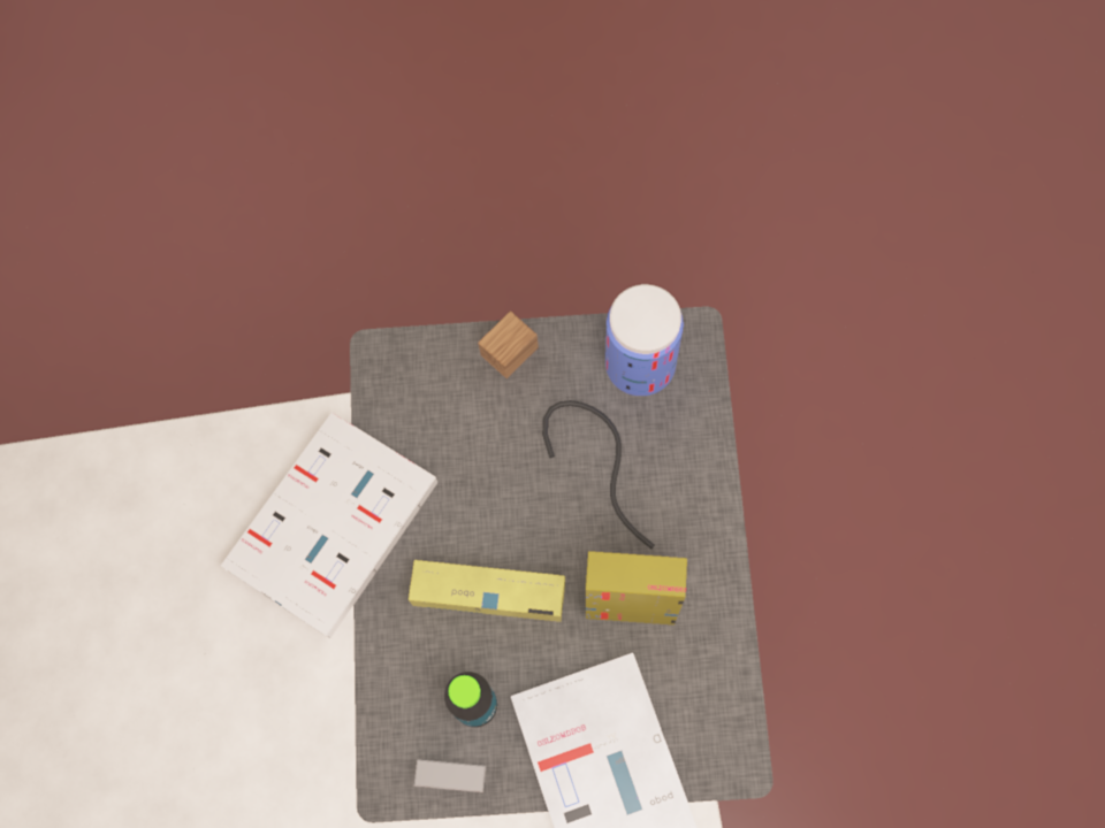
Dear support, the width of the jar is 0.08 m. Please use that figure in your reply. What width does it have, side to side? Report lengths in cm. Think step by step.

Real span = 8.0 cm (as stated)
No estimate is needed, so the answer is 8.0 cm.
